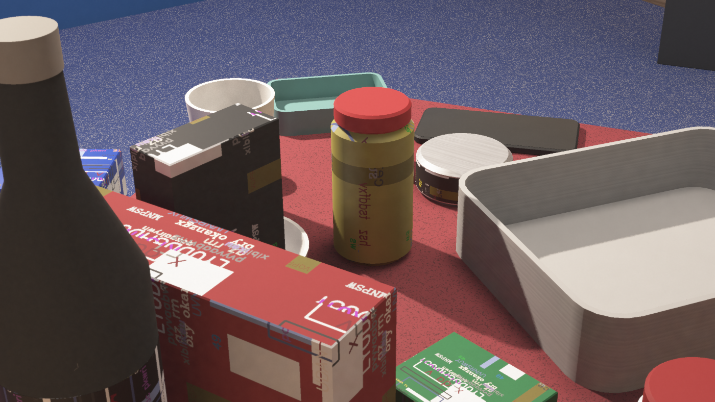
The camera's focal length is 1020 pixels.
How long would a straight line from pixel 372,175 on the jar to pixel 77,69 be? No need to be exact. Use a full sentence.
From pixel 372,175 on the jar to pixel 77,69 it is 2.92 metres.
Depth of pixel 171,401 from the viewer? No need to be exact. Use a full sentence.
The depth of pixel 171,401 is 0.54 metres.
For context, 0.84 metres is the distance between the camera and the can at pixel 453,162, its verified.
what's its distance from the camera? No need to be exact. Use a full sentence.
Relative to the camera, the can at pixel 453,162 sits at a depth of 0.84 metres.
